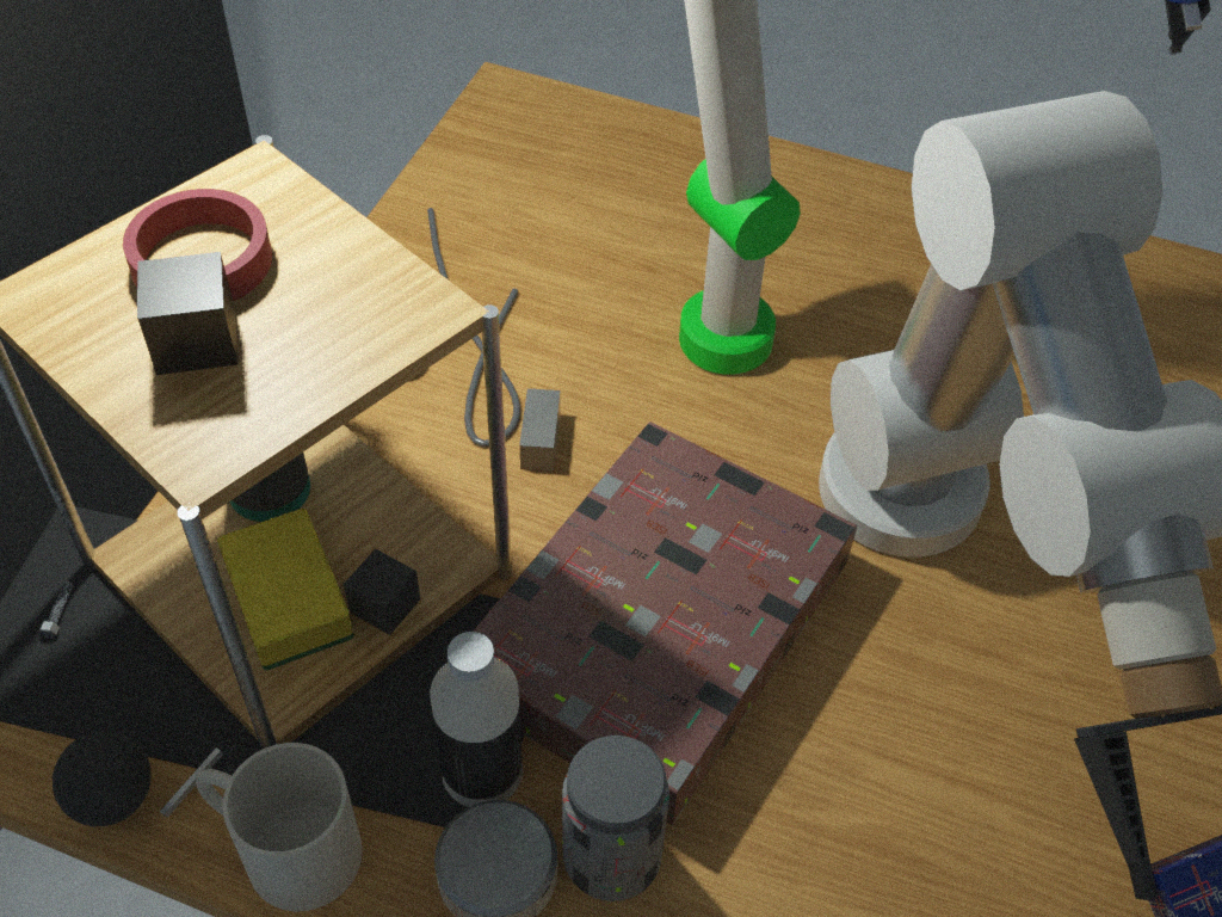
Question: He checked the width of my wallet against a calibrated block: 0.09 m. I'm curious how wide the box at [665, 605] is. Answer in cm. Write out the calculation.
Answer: Depth ≈ 109.8 cm
Edge pixels: (551, 538), (767, 681)
Size in the image = sqrt((767 - 551)^2 + (681 - 538)^2) = 259 px
Focal length ≈ 1410 px
True size = depth * size in the image / focal length = 109.8 * 259 / 1410 = 20.2 cm
